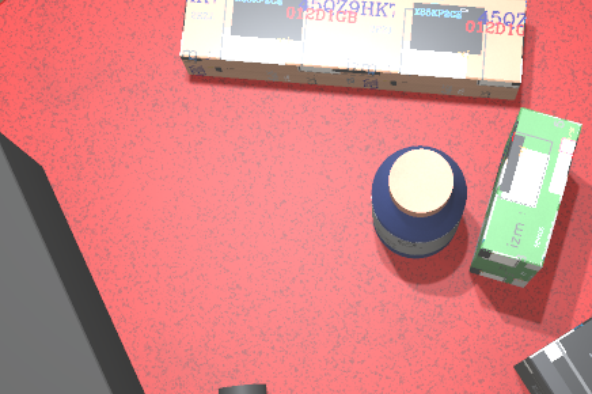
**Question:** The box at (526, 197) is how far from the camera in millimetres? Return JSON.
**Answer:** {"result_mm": 642}

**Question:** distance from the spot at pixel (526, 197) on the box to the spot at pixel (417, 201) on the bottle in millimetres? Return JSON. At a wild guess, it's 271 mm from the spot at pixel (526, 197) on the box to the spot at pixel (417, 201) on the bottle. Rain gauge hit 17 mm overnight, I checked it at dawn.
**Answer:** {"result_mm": 52}

